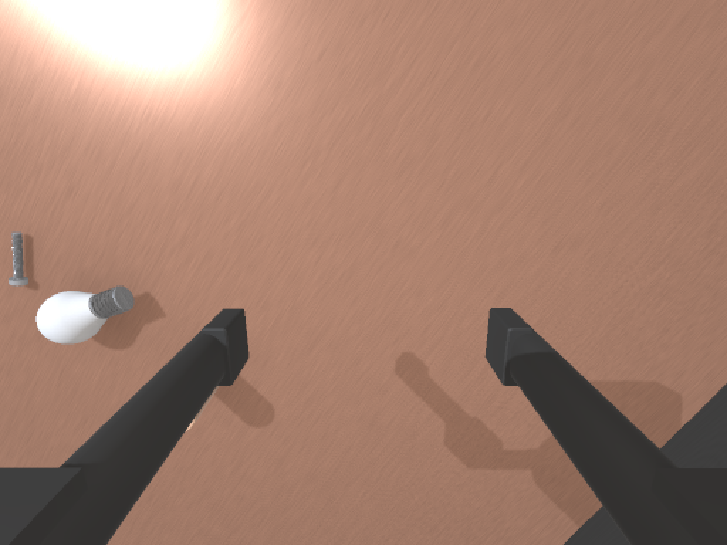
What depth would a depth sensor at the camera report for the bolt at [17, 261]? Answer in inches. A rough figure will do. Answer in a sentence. It's about 9 inches away.
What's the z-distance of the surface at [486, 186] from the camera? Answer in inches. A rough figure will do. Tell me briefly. Depth: 9 inches.
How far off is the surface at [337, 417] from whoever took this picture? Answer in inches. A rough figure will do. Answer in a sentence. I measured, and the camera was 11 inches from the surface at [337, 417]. That's given as 11 inches.
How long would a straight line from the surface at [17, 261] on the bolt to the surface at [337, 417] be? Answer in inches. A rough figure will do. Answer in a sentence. It comes to 10 inches.
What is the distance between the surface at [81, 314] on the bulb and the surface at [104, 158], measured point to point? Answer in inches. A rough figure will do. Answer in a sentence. It comes to 4 inches.
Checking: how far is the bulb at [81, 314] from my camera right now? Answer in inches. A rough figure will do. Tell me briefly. Depth: 9 inches.
